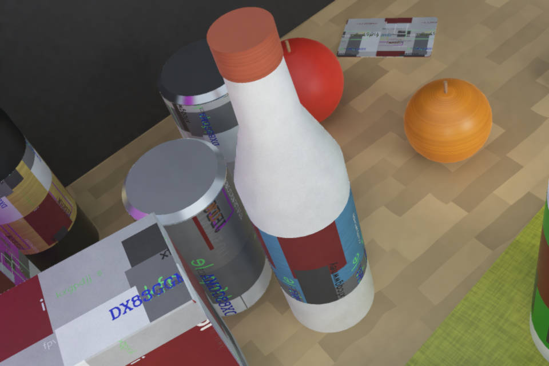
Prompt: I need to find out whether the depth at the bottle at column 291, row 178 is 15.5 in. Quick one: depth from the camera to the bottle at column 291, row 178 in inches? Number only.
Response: 12.5

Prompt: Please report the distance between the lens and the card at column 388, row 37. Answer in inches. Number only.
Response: 23.7

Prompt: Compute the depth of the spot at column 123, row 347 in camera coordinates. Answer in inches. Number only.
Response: 11.4

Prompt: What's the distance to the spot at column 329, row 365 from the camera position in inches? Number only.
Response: 16.5

